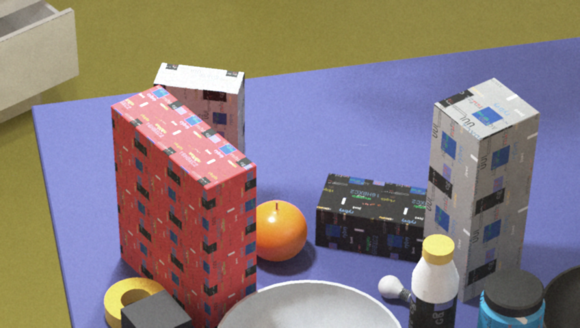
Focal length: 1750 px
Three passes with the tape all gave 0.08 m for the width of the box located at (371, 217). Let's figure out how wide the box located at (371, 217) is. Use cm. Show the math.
Real size ≈ 8.0 cm (your figure)
No estimate is needed, so the answer is 8.0 cm.
